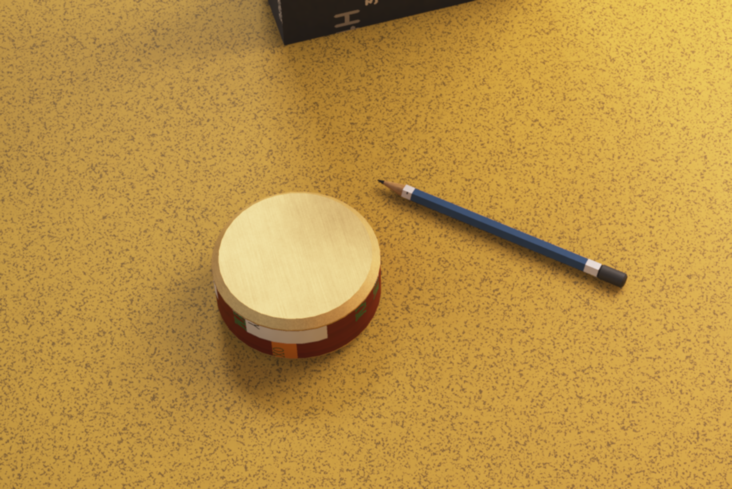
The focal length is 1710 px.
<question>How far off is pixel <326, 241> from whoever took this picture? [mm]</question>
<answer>861 mm</answer>
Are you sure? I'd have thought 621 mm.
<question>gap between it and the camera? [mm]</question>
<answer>861 mm</answer>
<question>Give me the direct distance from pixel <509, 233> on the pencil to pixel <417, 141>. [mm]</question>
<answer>84 mm</answer>
